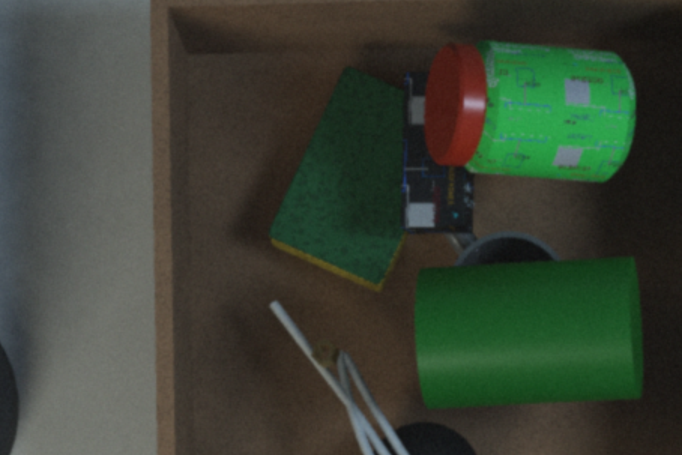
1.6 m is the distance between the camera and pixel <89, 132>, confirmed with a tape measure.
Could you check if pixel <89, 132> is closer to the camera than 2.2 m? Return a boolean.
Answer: true
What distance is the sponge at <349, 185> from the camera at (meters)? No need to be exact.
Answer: 1.6 m
